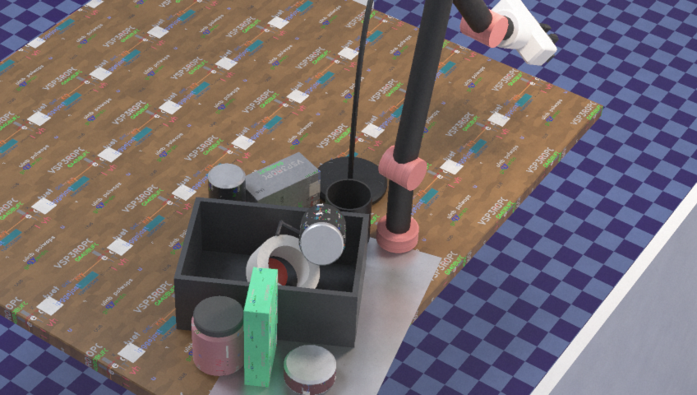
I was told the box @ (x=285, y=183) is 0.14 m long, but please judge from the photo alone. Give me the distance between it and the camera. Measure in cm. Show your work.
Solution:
Physical span ≈ 13.5 cm
Edges: (246, 177), (319, 181)
Span in the image = sqrt((319 - 246)^2 + (181 - 177)^2) = 73 px
Focal length ≈ 1500 px
Distance from the camera = focal length * physical span / span in the image = 1500 * 13.5 / 73 = 277.4 cm
